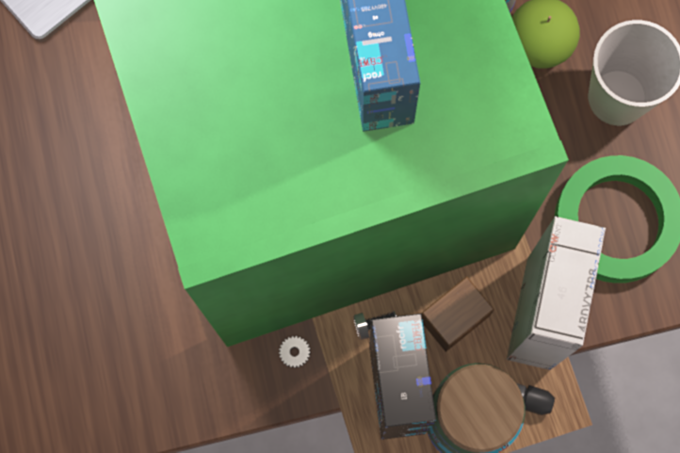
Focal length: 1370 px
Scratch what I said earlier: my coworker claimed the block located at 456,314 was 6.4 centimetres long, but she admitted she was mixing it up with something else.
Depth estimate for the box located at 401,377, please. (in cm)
102.6 centimetres

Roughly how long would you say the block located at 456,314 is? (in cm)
5.4 centimetres

